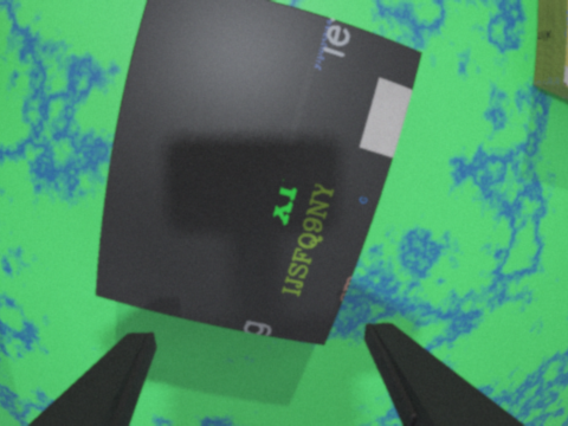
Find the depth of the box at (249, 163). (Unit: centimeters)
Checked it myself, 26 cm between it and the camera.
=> 26 cm
